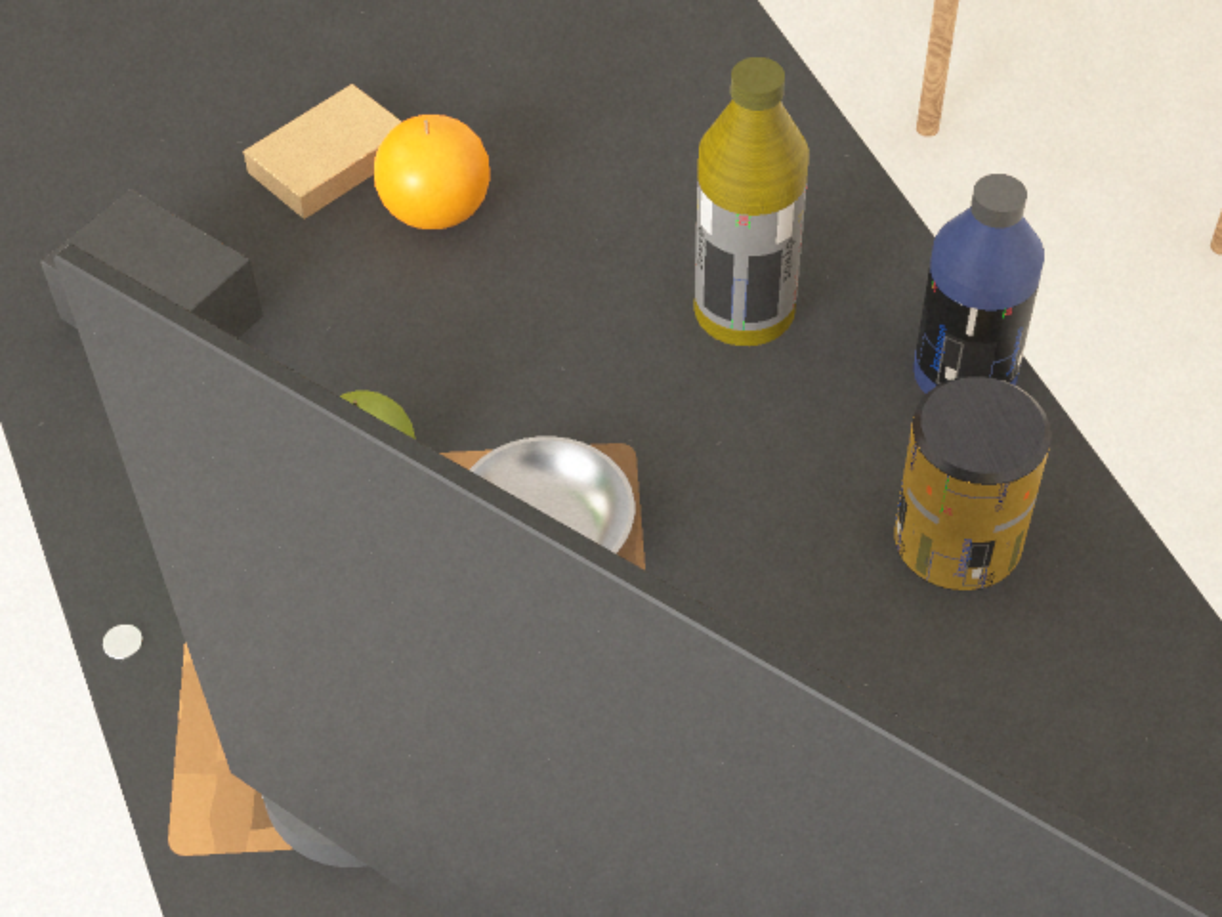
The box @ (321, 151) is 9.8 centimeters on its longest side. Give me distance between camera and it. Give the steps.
Actual span = 9.8 cm (your figure)
Opposite edges: (268, 188), (389, 112)
Apparent span = √((389 − 268)² + (188 − 112)²) = 143 px
Focal length ≈ 2010 px
Distance from the camera = focal length × actual span ÷ apparent span = 2010 × 9.8 ÷ 143 = 137.7 cm
